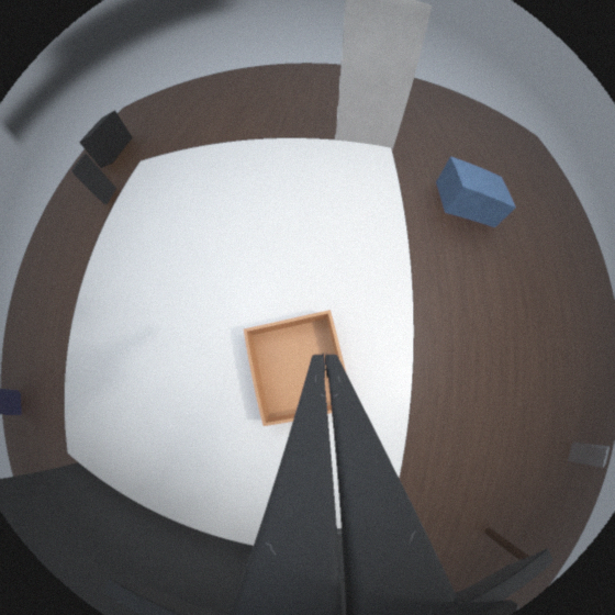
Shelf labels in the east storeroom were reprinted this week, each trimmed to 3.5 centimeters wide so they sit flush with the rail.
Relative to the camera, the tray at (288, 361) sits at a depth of 43 centimeters.
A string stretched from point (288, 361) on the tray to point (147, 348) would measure 33.9 centimeters.
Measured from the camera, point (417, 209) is 130 centimeters away.
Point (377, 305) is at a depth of 45.8 centimeters.
